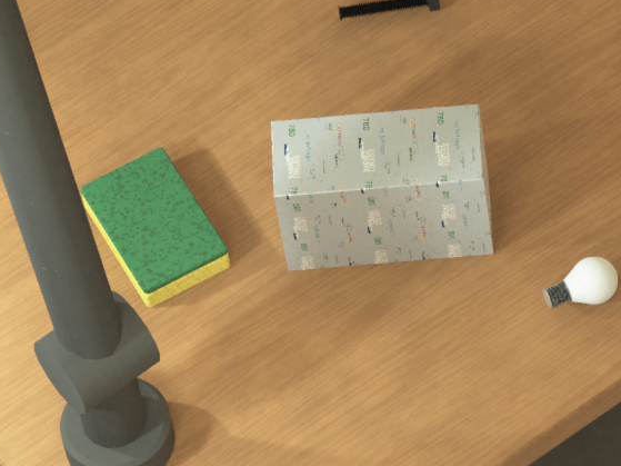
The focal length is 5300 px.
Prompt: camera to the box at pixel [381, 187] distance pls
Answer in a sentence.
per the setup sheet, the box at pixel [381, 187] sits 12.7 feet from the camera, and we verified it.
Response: No need to estimate: it's 12.7 feet.

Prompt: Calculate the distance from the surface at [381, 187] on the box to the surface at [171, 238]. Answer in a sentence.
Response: I get 0.6 feet.

